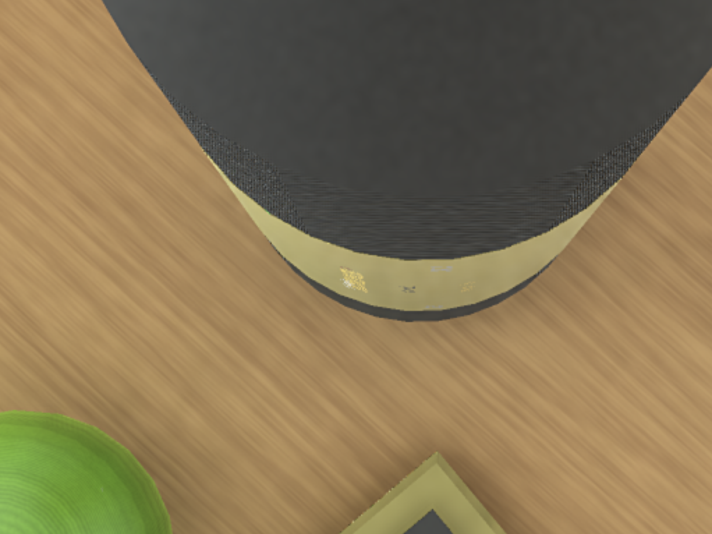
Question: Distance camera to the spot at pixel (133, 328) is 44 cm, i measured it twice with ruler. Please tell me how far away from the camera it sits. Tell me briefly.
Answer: The depth is 44 cm.

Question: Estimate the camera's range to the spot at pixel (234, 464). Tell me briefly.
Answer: The depth is 43.6 cm.

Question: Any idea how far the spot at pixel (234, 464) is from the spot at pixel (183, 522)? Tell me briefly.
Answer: It comes to 1.8 cm.

